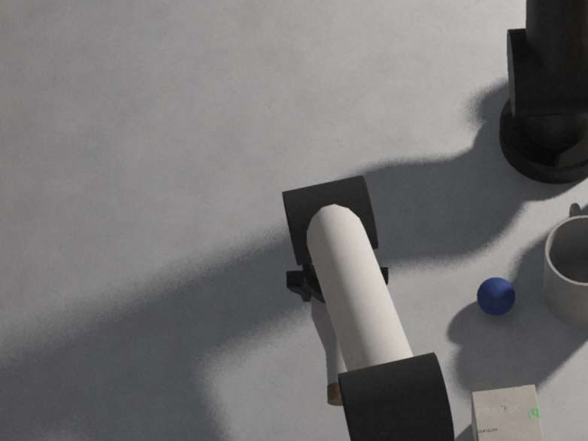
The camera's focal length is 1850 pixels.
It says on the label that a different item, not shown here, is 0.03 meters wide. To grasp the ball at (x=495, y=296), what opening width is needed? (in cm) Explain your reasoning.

Distance from the camera ≈ 205.0 cm
Edge pixels: (482, 283), (509, 309)
Apparent size = √((509 - 482)² + (309 - 283)²) = 37 px
True size = distance from the camera × apparent size / focal length = 205.0 × 37 / 1850 = 4.1 cm
